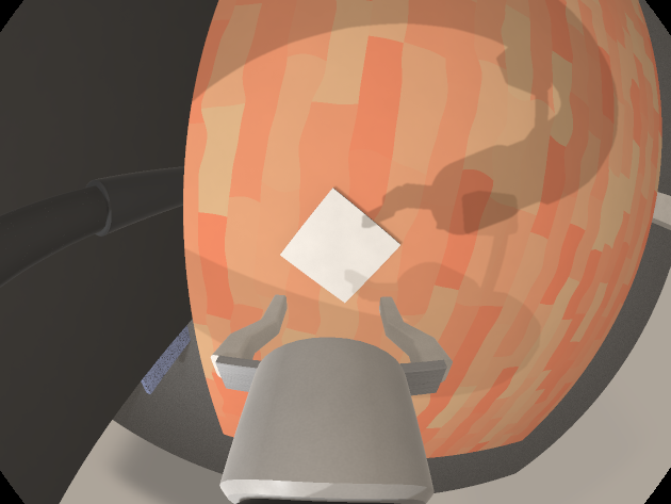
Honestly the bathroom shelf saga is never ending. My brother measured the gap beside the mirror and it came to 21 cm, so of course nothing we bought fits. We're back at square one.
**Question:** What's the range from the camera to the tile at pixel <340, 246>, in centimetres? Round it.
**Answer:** 27

